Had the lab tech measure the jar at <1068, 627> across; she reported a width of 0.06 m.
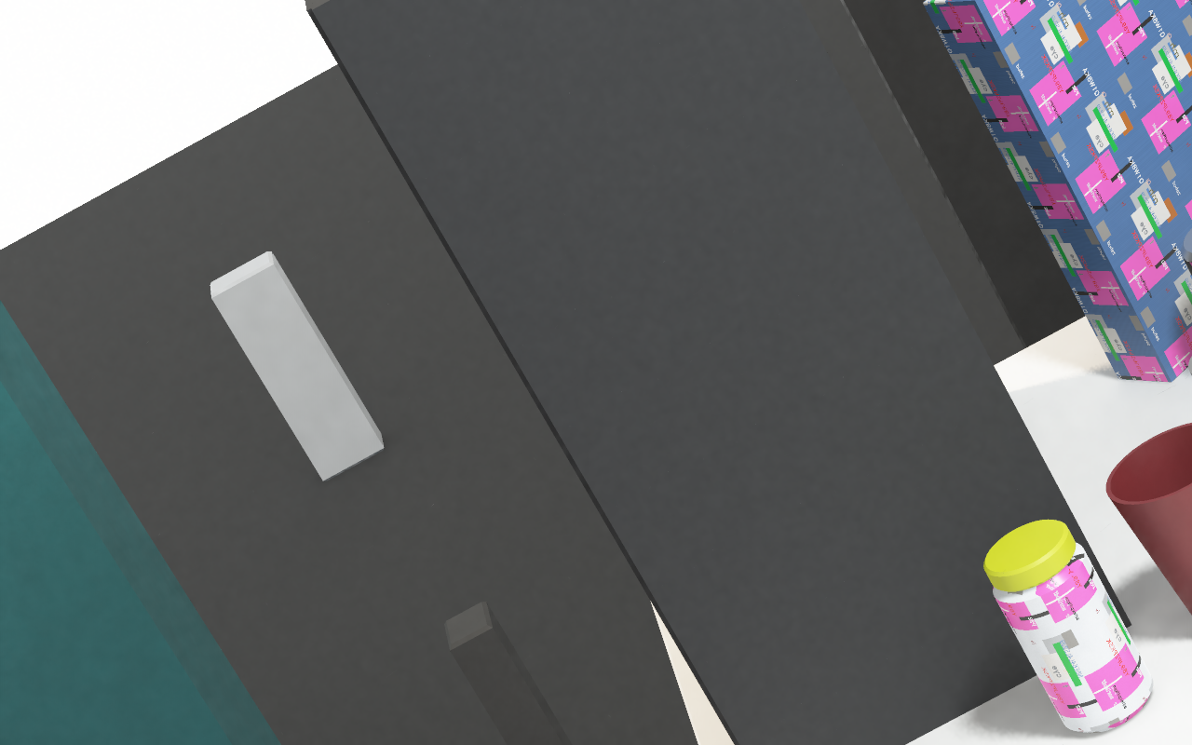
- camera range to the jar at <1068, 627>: 2.52 m.
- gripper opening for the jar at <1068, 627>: 0.06 m.
